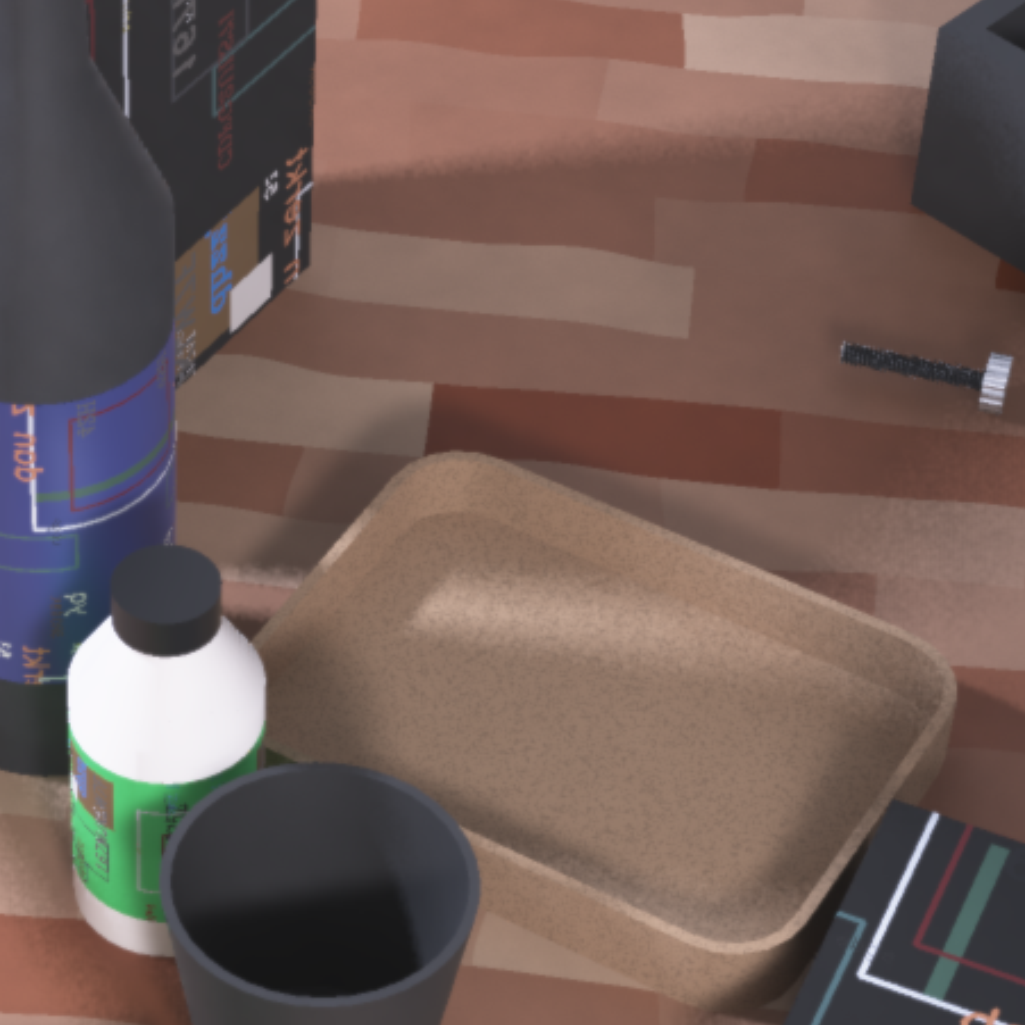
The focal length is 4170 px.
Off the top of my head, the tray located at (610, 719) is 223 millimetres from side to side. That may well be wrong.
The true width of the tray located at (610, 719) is 189 millimetres.
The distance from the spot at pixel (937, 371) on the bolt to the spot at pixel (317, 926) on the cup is 318 millimetres.
